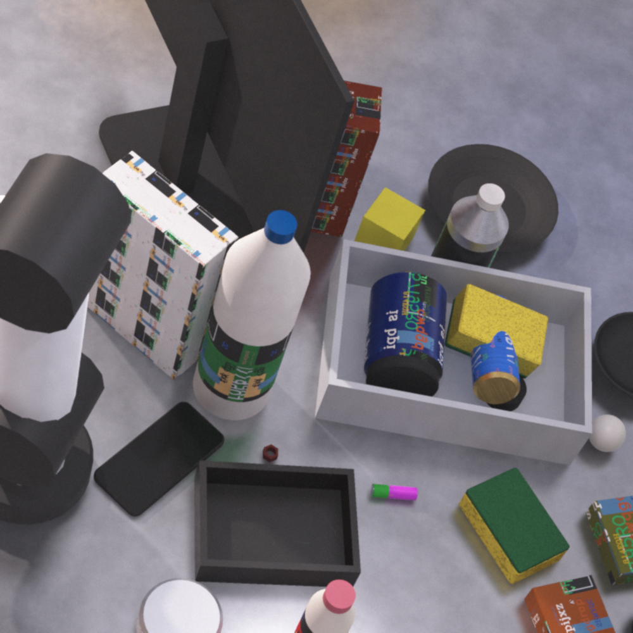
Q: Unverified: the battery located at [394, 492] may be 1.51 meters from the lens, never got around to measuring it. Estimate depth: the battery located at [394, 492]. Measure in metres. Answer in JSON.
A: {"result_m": 1.78}
